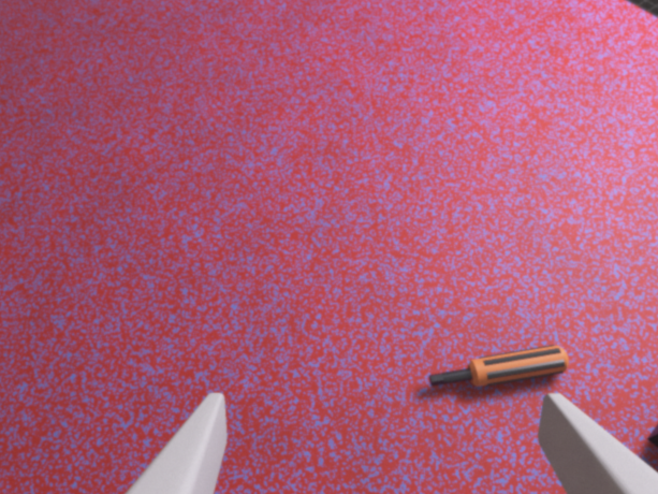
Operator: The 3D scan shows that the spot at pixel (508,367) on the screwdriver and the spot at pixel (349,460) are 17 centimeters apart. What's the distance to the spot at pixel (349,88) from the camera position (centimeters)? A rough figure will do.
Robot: The depth is 74 centimeters.
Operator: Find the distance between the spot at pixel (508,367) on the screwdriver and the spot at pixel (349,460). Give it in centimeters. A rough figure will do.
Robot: No need to estimate: it's 17 centimeters.
